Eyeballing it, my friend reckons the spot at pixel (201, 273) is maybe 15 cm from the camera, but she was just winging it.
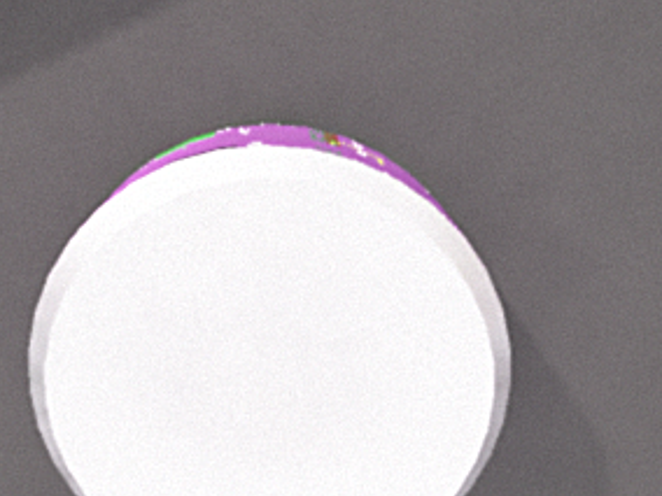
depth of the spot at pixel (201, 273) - 12.9 cm
